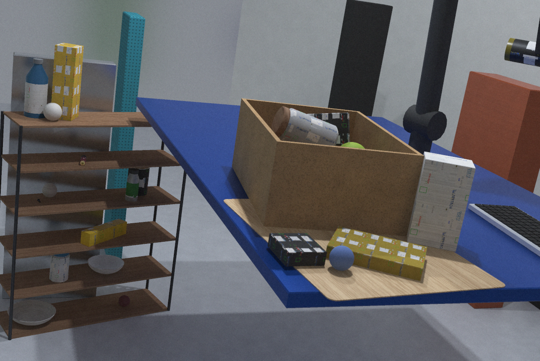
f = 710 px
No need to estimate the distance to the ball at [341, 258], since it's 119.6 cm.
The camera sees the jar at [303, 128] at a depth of 149.2 cm.
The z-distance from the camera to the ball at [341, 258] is 119.6 cm.
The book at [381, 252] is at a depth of 126.4 cm.
